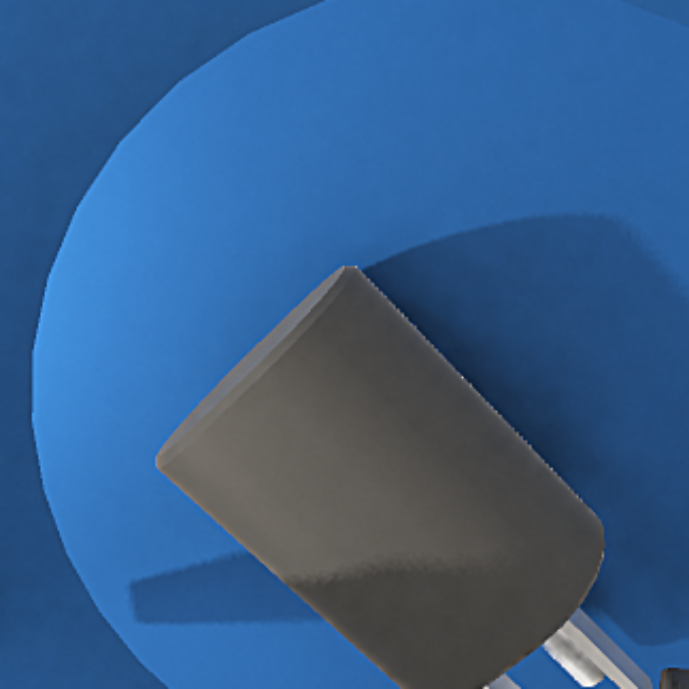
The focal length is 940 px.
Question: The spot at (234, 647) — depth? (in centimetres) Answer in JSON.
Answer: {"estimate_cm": 13.2}

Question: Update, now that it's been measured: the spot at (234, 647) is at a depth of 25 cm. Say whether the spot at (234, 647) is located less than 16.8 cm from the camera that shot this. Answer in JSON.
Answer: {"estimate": false}

